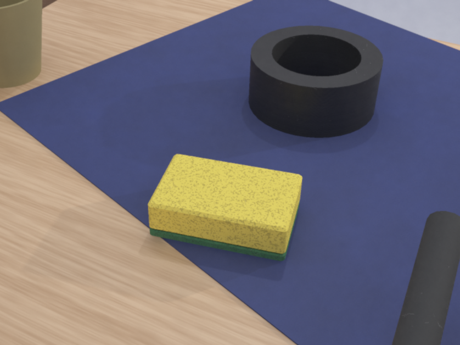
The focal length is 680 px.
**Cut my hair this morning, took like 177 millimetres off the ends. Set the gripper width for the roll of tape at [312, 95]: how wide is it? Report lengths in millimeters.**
107

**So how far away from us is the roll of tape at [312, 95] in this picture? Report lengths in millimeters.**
544

